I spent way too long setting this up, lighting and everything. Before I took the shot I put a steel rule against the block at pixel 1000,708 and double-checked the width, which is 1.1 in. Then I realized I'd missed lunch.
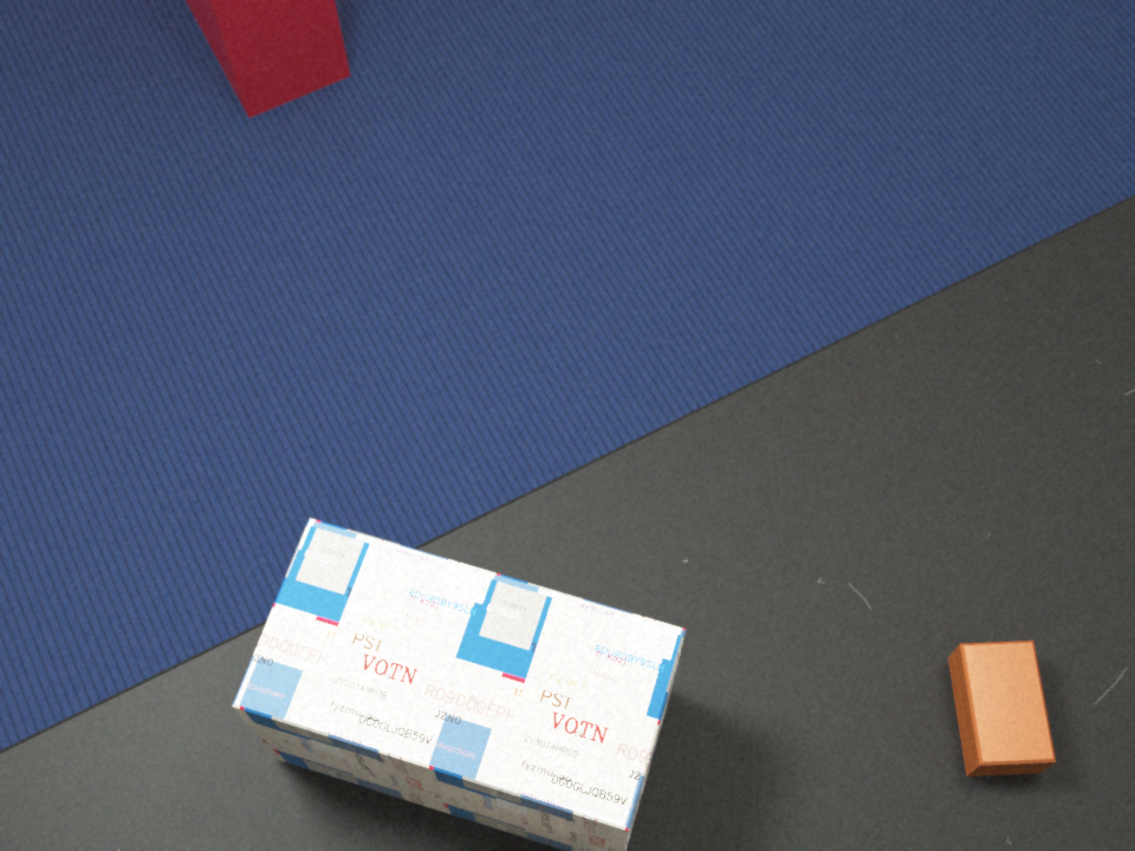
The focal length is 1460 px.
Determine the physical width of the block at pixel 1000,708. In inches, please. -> 1.1
